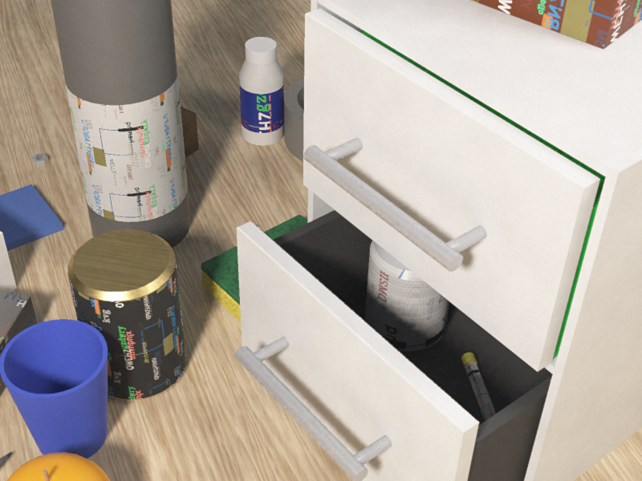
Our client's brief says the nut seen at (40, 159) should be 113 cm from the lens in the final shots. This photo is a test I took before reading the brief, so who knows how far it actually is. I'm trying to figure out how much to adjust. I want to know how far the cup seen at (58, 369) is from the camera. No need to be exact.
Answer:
67 cm.
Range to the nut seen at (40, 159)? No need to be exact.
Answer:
92 cm.
